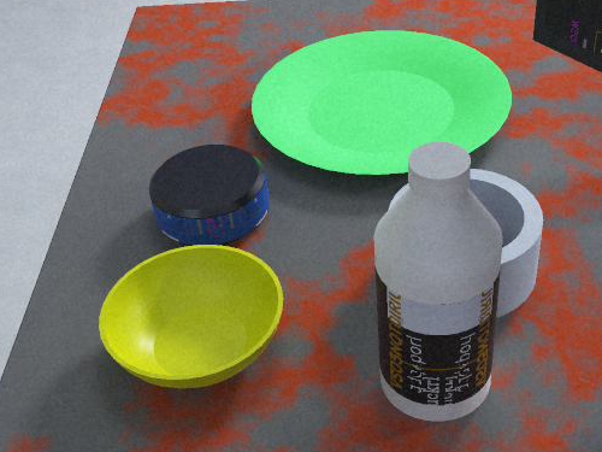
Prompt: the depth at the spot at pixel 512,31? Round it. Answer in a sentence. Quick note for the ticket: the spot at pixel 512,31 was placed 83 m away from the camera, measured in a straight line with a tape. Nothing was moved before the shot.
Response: Roughly 83 cm. The 83 m figure must have the wrong number or unit.

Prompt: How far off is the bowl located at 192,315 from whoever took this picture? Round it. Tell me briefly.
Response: Around 58 cm.

